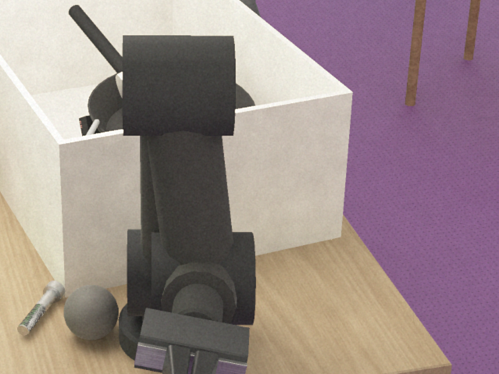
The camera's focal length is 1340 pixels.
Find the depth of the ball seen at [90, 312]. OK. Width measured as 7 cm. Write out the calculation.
Real span: about 7.0 cm (given)
Endpoints: (63, 312), (118, 312)
Apparent span = 118 - 63 = 55 px
Depth = focal length * real span / apparent span = 1340 * 7.0 / 55 = 170.5 cm
